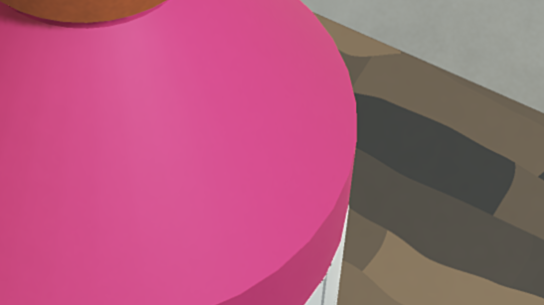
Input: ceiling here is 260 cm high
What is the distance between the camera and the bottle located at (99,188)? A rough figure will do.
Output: 21 cm.
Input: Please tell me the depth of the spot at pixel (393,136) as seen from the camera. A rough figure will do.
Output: 37 cm.
